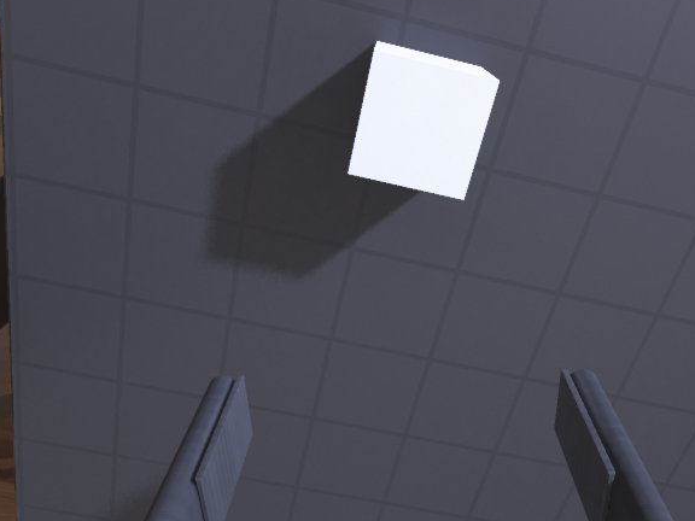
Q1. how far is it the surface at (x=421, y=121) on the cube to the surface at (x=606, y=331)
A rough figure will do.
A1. roughly 14 centimetres

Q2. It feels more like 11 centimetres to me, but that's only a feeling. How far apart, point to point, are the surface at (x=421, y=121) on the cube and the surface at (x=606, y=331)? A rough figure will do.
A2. Roughly 14 centimetres.

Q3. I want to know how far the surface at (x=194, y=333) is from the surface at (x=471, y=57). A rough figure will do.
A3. Just about 16 centimetres.

